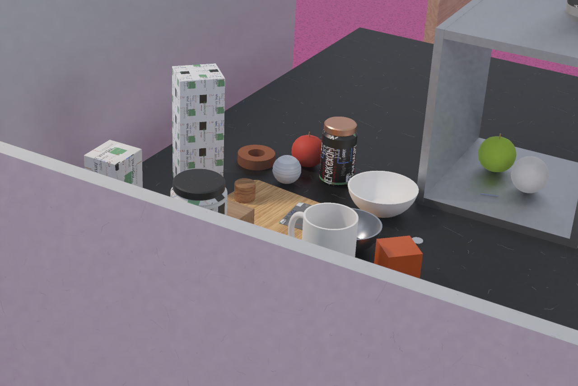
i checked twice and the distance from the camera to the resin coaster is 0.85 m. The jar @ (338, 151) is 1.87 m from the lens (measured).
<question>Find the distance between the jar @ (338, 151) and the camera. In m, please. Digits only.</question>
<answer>1.87</answer>
